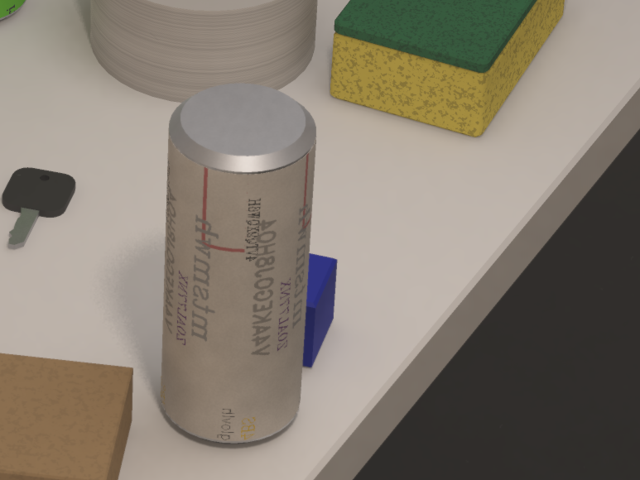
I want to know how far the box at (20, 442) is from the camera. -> ~1.26 meters
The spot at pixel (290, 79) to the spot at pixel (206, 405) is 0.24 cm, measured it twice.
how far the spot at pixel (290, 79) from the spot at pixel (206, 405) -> Roughly 0.24 meters. The 0.24 cm figure must have the wrong number or unit.
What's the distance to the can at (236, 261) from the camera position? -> ~1.25 meters
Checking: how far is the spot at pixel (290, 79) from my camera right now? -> ~1.49 meters
